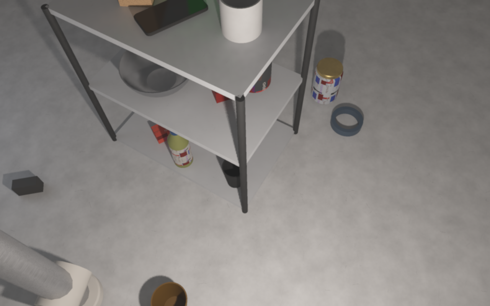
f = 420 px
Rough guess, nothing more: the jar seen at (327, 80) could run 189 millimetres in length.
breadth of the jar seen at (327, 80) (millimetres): 82
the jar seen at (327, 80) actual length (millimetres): 150
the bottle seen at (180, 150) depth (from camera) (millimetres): 1165
